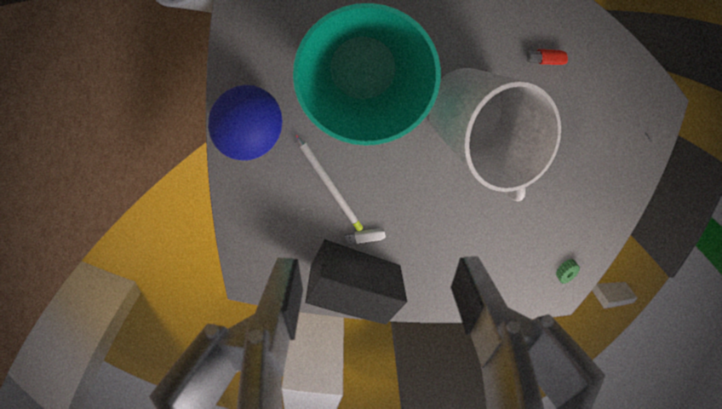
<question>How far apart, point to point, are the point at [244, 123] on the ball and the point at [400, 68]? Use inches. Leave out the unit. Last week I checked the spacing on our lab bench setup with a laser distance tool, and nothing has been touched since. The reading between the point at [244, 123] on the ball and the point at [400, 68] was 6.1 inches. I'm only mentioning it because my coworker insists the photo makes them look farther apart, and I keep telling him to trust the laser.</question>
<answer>6.1</answer>
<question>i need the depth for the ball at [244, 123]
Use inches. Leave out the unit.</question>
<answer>8.6</answer>
